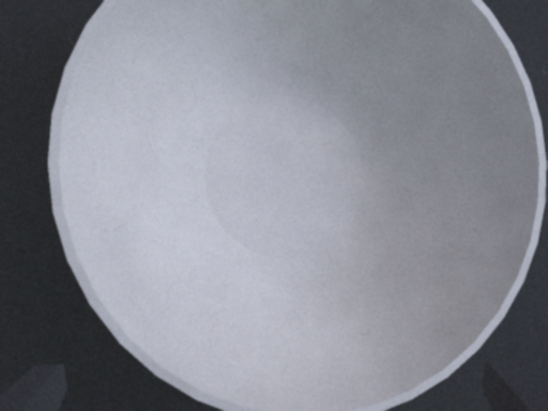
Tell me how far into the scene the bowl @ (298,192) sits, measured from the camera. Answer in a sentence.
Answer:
It's 22.9 centimeters away.
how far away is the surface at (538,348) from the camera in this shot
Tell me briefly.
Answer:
Estimated at 25.4 centimeters.
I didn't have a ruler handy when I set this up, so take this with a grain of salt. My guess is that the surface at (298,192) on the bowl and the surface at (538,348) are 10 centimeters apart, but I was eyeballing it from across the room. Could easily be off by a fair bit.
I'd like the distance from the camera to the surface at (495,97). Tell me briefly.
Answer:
Around 20.6 centimeters.
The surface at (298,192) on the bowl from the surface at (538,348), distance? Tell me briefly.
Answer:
Around 14.1 centimeters, point to point.
